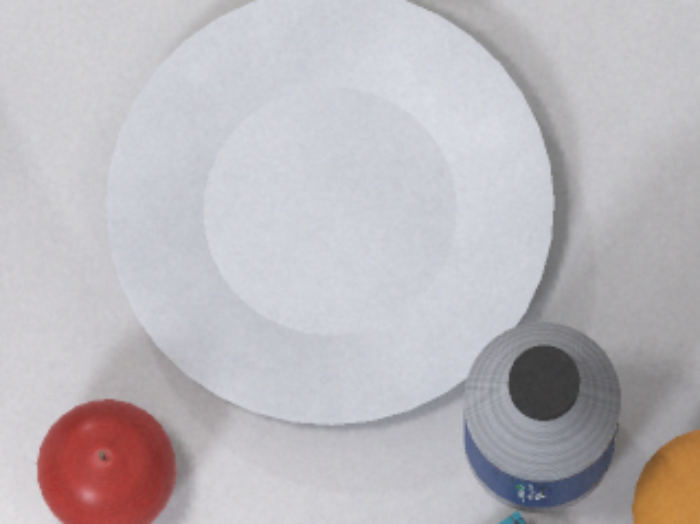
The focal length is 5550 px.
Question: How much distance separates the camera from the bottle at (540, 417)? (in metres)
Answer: 2.33 meters

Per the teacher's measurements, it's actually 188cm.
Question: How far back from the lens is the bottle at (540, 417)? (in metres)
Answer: 1.88 meters

